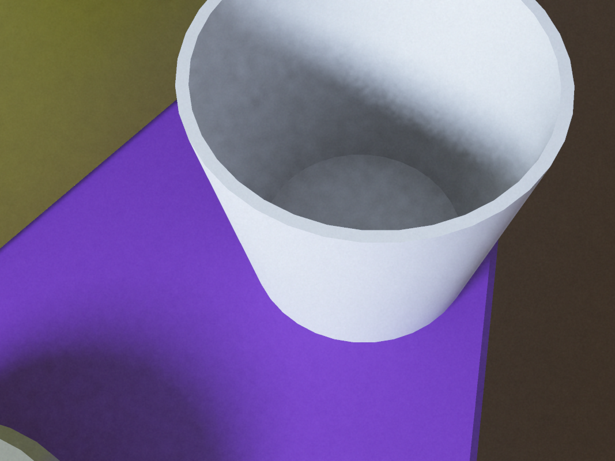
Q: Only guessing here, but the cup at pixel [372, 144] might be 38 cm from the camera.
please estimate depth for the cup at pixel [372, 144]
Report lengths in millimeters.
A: 314 millimetres
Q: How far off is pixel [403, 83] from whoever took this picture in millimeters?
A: 294 millimetres
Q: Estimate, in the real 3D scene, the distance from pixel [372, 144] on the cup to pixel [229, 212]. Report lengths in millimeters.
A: 81 millimetres
